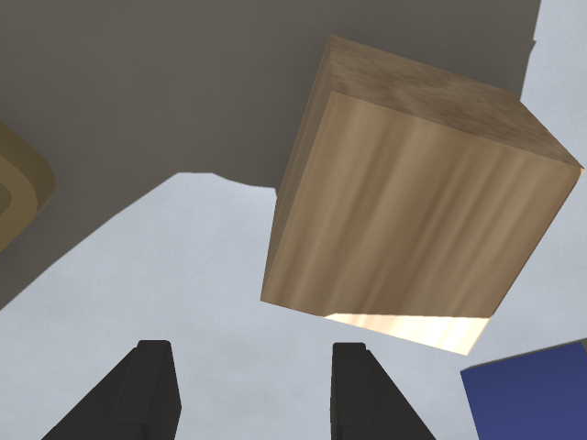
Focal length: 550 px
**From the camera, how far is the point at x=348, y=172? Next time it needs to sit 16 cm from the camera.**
The range from the camera to the point at x=348, y=172 is 11.5 cm.

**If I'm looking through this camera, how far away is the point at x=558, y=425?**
The camera depth at the point at x=558, y=425 is 18.2 cm.

